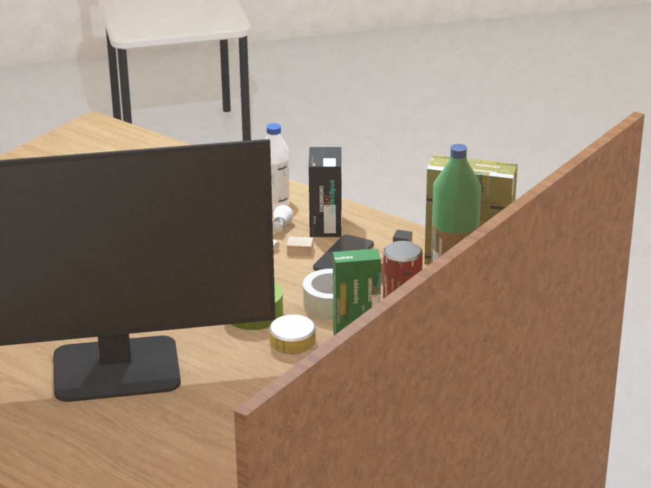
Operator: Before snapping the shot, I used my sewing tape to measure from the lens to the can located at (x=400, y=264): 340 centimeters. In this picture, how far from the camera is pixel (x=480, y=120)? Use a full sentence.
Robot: The distance from the camera to pixel (x=480, y=120) is 628 centimeters.
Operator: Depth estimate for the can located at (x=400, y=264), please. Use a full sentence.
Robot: Seen from the camera, the can located at (x=400, y=264) lies at a depth of 340 centimeters.
